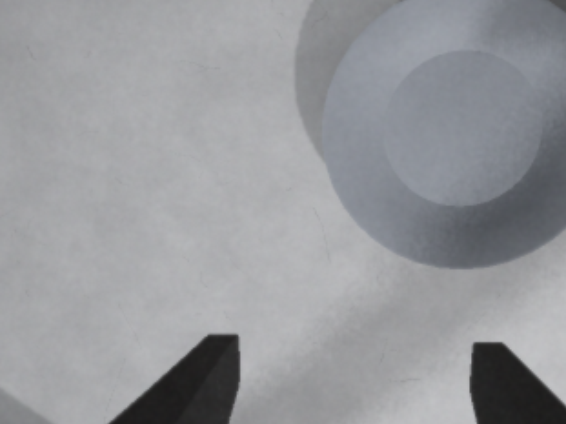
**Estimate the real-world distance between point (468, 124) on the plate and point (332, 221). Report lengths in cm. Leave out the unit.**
12.6

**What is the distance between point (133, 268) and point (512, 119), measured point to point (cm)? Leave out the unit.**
32

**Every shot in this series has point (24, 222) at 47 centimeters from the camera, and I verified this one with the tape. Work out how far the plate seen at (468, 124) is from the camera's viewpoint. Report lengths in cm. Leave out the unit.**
37.7

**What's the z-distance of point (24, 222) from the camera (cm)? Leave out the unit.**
47

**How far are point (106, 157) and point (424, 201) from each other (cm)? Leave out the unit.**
24.8

